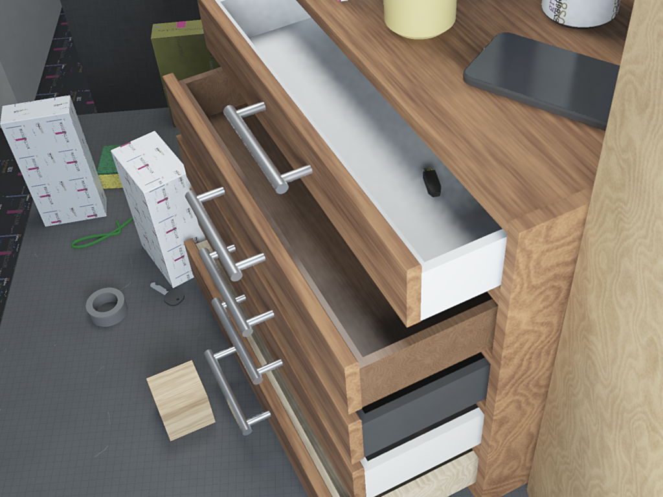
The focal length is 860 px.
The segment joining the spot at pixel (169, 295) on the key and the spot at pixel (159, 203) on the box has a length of 5.7 inches.
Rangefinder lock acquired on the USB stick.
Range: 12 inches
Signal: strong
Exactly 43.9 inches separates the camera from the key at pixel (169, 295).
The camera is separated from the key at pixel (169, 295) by 43.9 inches.
